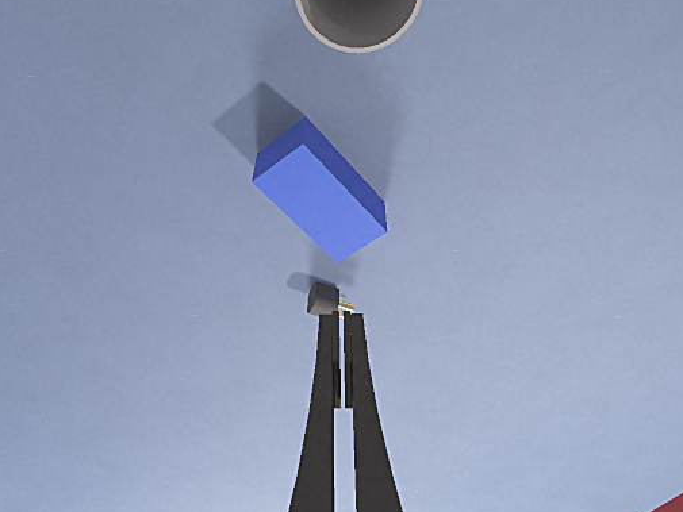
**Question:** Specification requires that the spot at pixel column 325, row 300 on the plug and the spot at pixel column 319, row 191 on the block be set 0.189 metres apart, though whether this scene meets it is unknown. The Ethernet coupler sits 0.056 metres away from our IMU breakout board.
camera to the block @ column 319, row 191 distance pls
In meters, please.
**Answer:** 0.532 metres

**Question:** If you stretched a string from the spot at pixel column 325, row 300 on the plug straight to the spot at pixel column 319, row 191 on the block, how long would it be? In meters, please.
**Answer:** 0.144 metres

